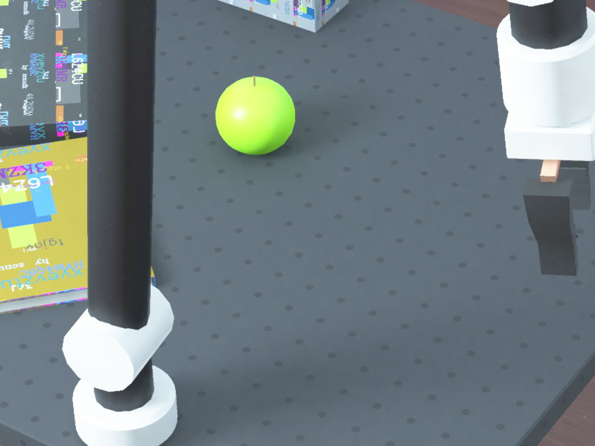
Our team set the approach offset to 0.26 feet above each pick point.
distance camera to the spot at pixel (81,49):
7 feet
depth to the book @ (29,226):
7 feet
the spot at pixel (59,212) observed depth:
7 feet
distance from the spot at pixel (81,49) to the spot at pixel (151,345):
2 feet
